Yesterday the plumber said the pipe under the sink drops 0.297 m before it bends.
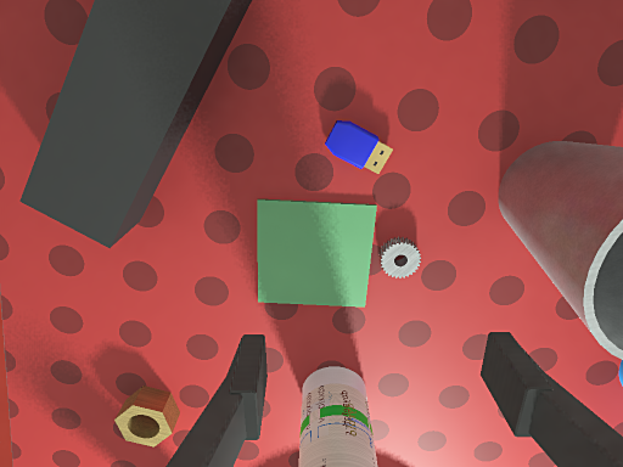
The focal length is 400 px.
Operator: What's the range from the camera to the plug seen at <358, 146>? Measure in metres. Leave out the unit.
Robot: 0.195
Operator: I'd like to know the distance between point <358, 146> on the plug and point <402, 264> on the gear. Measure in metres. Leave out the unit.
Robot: 0.071
